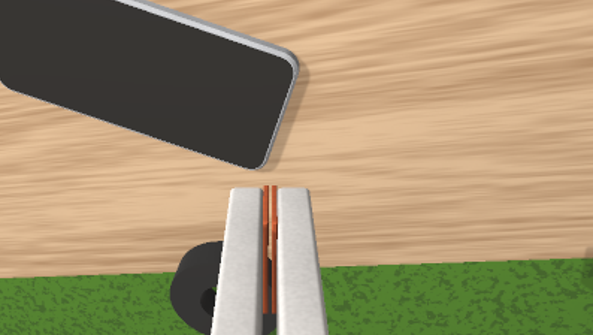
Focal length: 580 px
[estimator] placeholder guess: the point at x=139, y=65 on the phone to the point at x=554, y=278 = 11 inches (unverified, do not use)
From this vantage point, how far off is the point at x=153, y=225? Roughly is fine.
14 inches
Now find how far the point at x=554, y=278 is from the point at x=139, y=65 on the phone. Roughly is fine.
10 inches
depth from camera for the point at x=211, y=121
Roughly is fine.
11 inches
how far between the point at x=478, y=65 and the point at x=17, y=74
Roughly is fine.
9 inches
